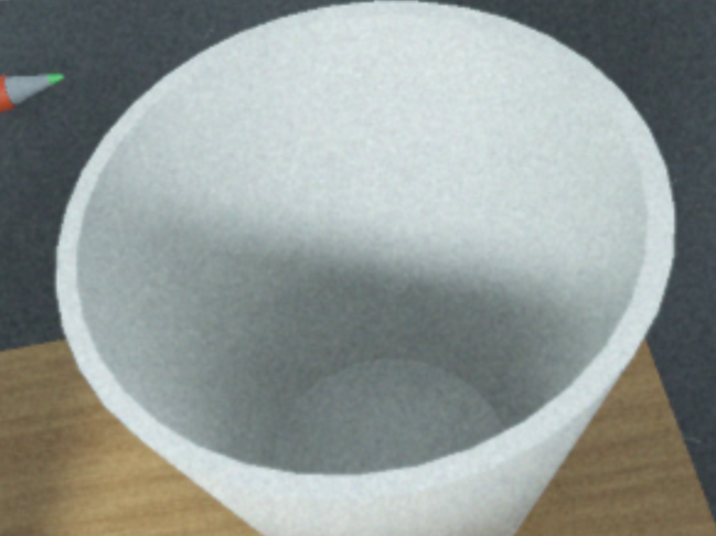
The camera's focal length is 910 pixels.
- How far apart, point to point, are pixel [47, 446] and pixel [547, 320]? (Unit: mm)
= 127
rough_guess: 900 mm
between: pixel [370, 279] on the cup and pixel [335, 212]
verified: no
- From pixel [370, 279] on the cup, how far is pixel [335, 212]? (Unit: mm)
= 22
